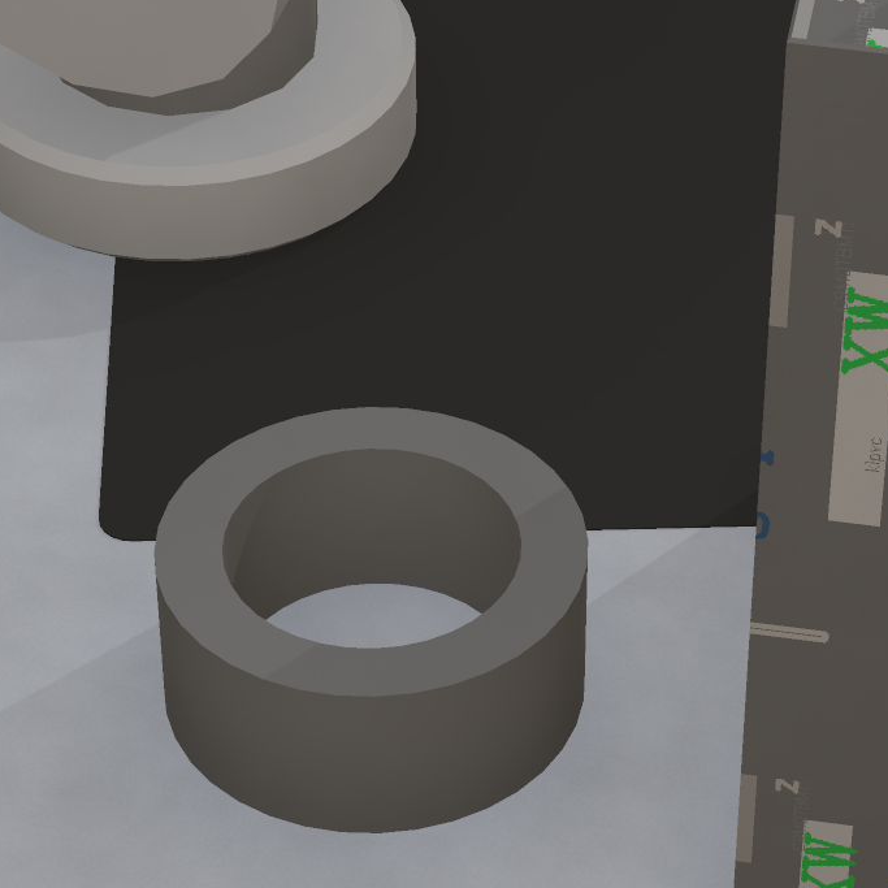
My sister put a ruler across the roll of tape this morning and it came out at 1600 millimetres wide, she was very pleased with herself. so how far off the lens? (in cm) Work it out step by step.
1600 millimetres can't be right, so I'll go by the picture.
Actual span: about 10.7 cm
Opposite edges: (159, 620), (585, 620)
Apparent span = 585 - 159 = 426 px
Focal length: about 3820 px
Distance = focal length * actual span / apparent span = 3820 * 10.7 / 426 = 95.9 cm
